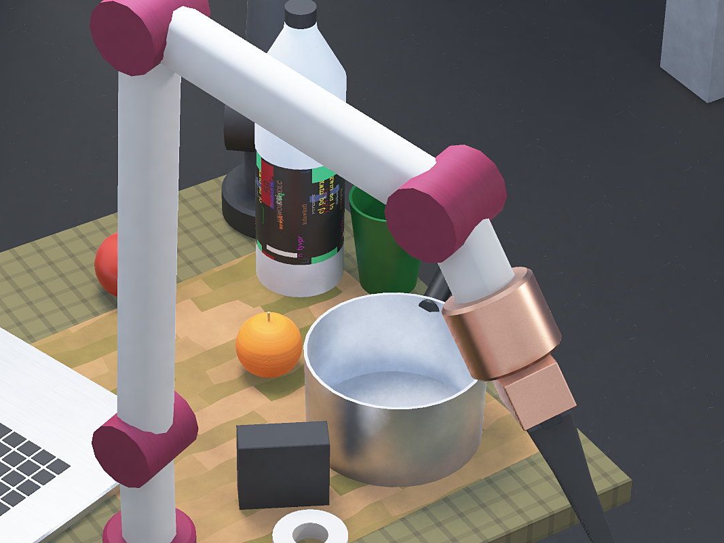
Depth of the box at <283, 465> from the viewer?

Maybe 243 centimetres.

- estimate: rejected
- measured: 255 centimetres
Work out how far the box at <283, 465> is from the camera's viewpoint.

255 centimetres.

